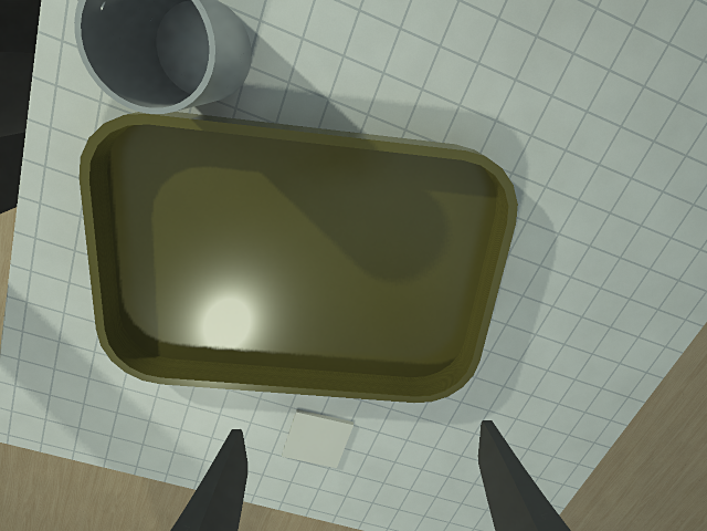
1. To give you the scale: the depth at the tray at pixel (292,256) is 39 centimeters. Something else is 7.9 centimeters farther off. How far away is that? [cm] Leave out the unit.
46.9
